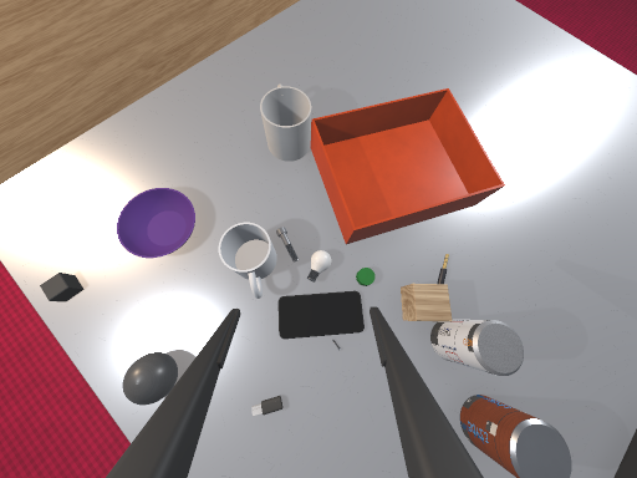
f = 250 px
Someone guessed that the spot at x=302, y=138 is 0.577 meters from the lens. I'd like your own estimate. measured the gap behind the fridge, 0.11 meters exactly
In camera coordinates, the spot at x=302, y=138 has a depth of 0.474 meters.
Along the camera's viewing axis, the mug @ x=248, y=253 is 0.458 meters out.
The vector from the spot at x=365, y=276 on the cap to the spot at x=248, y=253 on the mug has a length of 0.212 meters.
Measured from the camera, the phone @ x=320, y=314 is 0.429 meters away.
